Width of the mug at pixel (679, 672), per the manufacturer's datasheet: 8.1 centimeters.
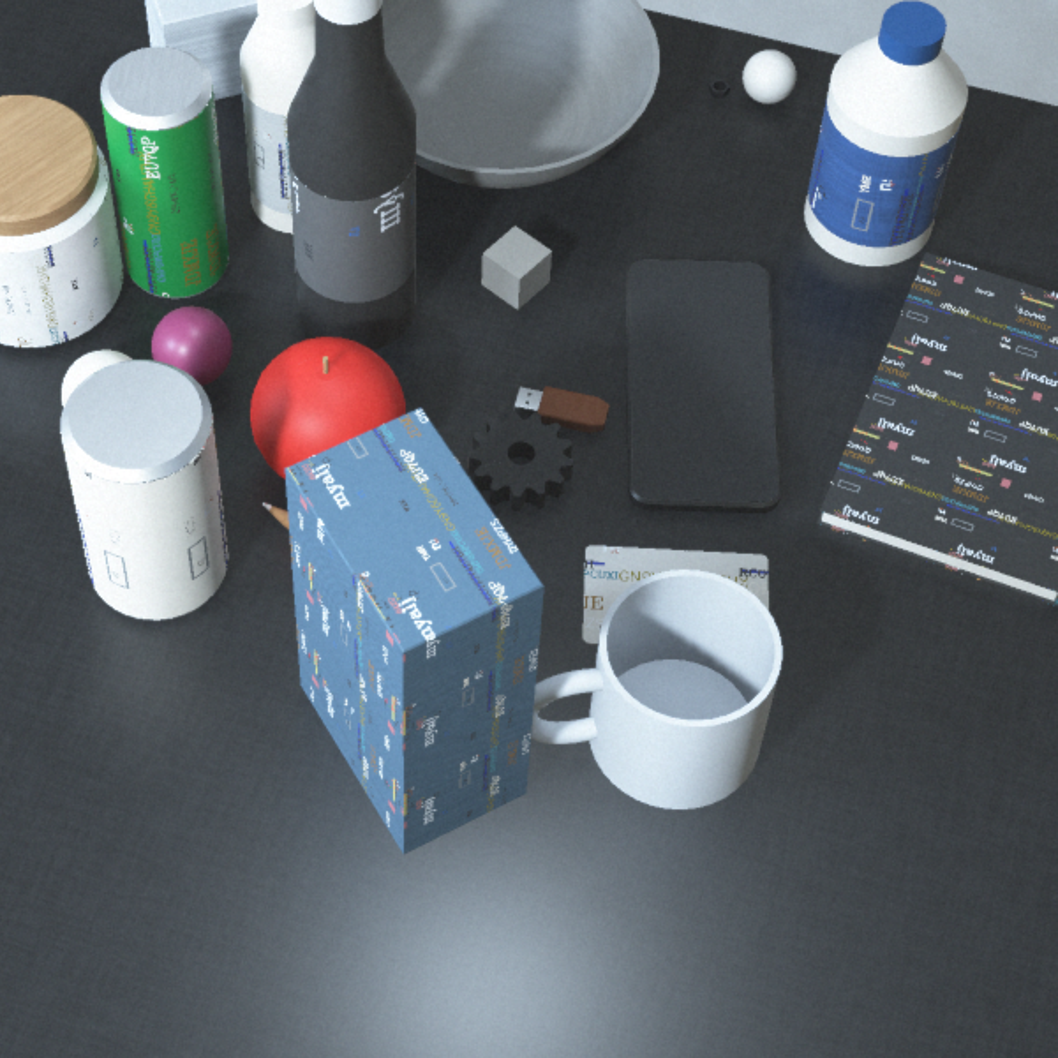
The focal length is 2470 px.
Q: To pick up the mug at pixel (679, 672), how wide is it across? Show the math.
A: Real size = 8.1 cm (given)
So the width is 8.1 cm.
